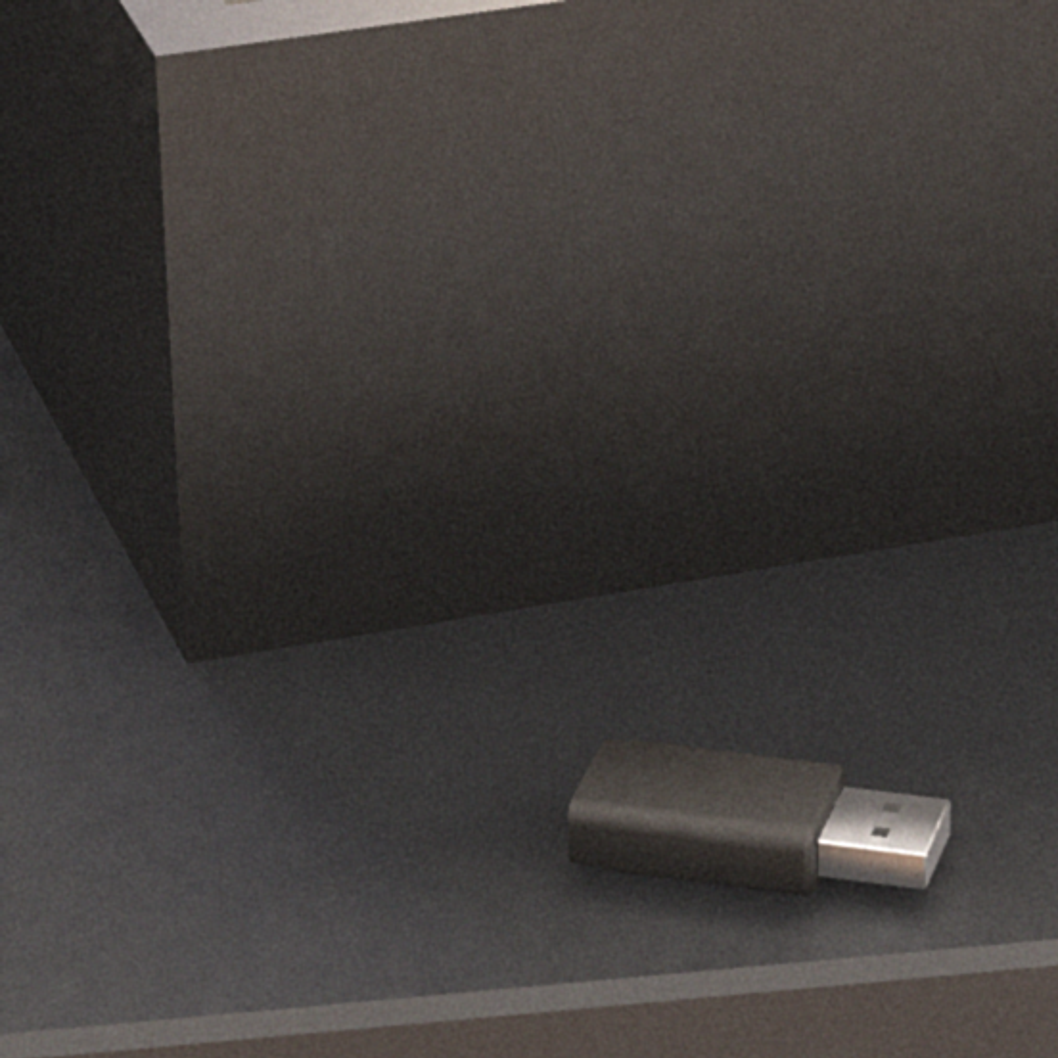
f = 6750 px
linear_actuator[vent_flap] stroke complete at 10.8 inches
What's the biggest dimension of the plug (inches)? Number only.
1.6
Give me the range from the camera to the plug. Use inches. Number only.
28.3
